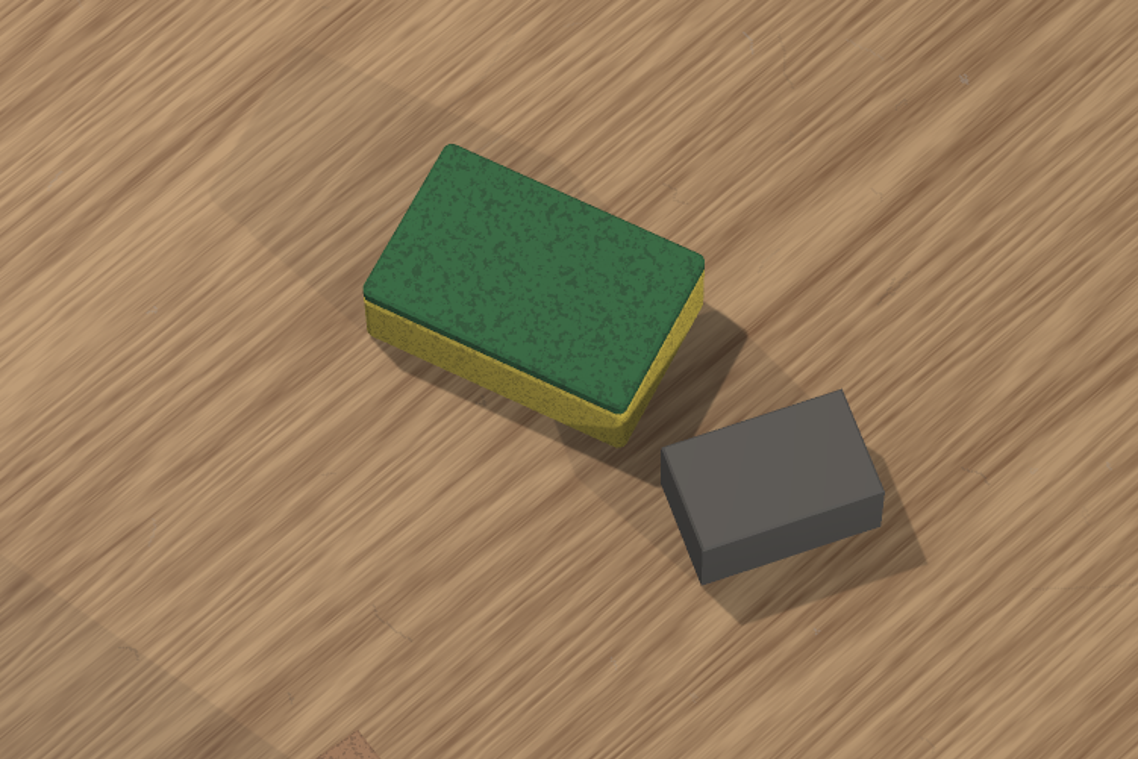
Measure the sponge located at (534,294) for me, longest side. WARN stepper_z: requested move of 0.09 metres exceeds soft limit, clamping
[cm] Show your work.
Depth ≈ 153.1 cm
Opposite edges: (396, 231), (673, 357)
Size in the image = √((673 - 396)² + (357 - 231)²) = 304 px
Focal length ≈ 5010 px
Physical size = depth · size in the image / focal length = 153.1 · 304 / 5010 = 9.3 cm
